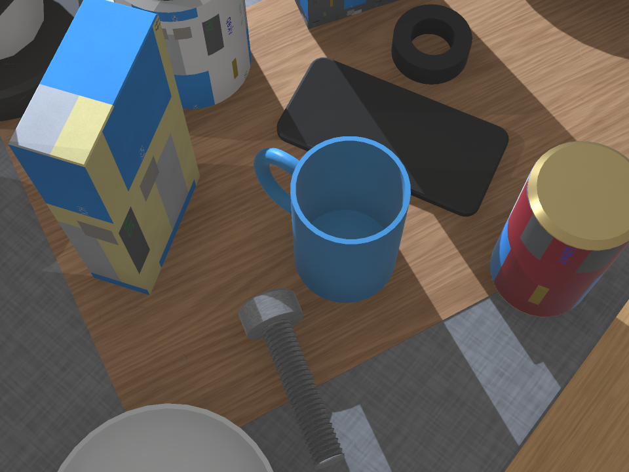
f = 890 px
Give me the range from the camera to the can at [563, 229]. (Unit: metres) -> 0.474 metres
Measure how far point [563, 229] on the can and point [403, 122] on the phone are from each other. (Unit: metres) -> 0.188 metres
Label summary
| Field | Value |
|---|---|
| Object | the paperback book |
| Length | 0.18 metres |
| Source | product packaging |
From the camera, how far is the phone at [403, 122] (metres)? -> 0.631 metres
